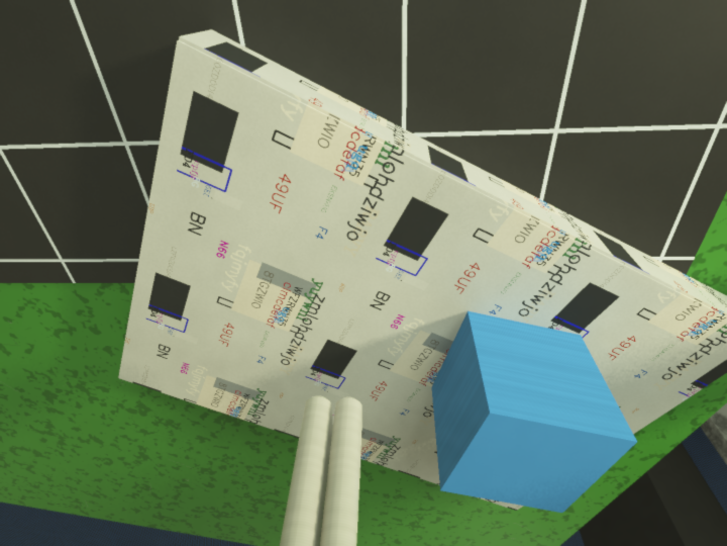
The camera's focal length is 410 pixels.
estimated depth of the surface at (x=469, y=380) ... 5.6 inches
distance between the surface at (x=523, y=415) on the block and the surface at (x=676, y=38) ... 4.9 inches
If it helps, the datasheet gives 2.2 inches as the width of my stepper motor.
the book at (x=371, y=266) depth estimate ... 5.9 inches
